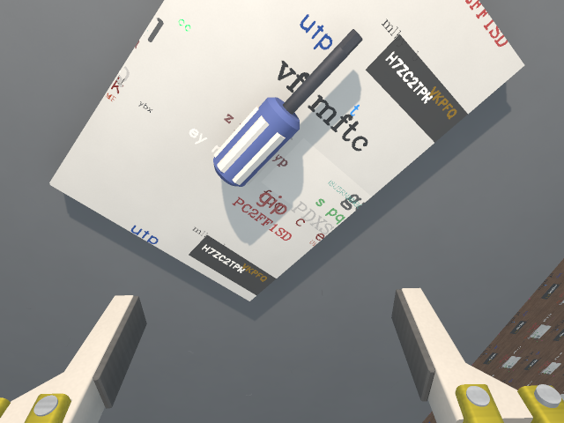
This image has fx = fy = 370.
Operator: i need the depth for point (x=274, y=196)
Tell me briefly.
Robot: Estimated at 242 mm.
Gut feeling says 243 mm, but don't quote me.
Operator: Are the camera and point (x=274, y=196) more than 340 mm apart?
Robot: No.
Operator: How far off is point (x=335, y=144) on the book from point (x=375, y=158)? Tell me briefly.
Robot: 28 mm
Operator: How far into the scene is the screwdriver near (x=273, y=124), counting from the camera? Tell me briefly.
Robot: 190 mm, roughly.
